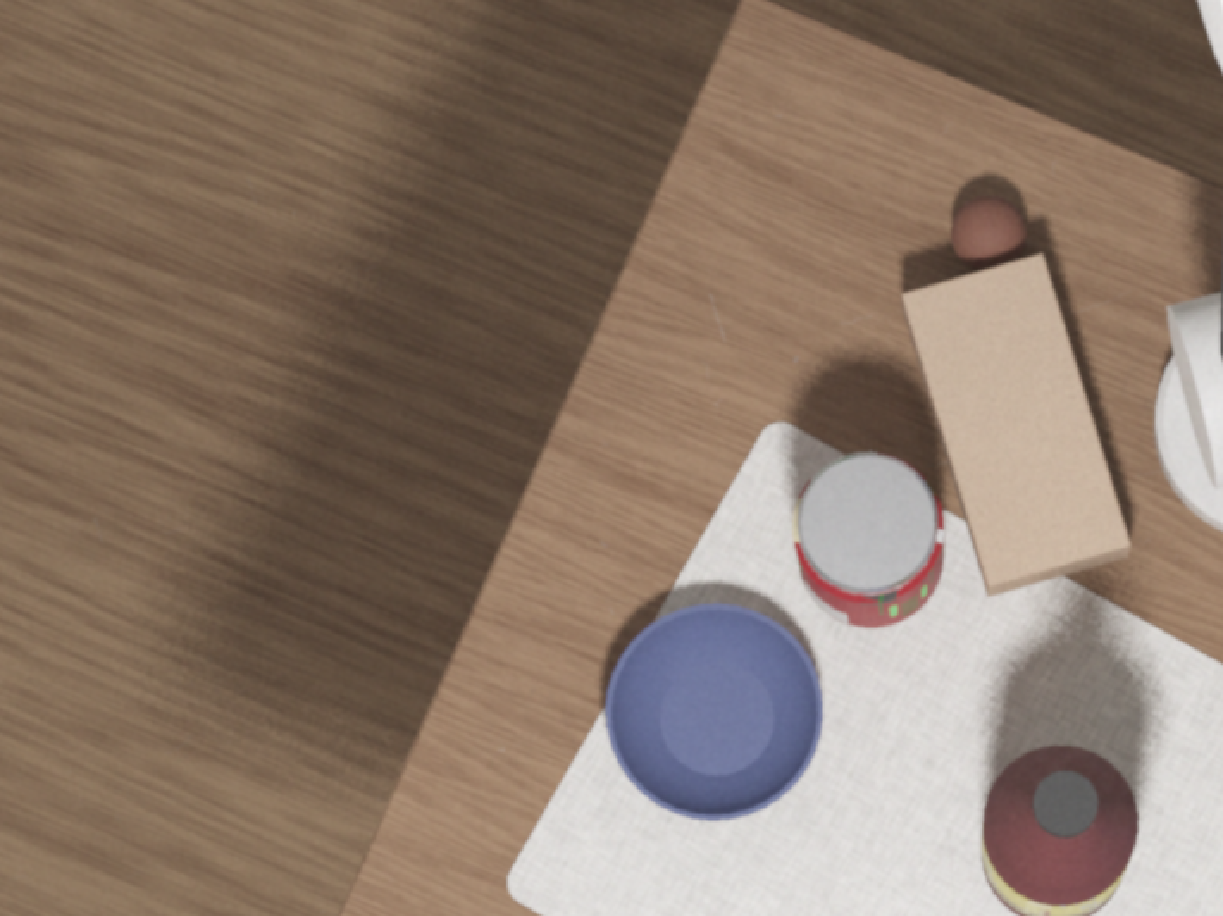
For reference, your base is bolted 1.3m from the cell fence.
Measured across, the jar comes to 0.07m.
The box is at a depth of 2.98m.
